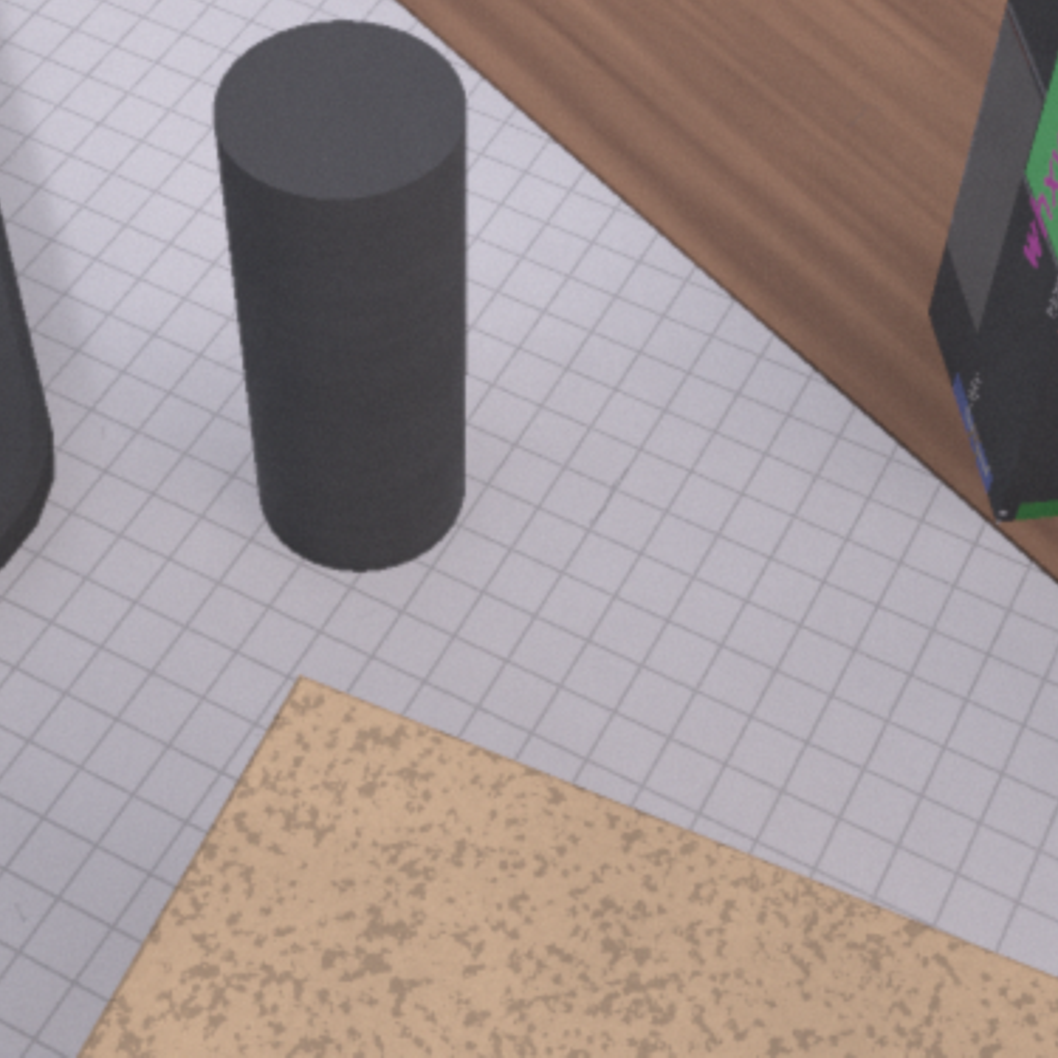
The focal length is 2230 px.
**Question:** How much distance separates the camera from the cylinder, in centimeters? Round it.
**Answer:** 26 cm from the camera.

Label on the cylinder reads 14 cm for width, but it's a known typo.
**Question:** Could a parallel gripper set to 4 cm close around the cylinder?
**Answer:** Yes

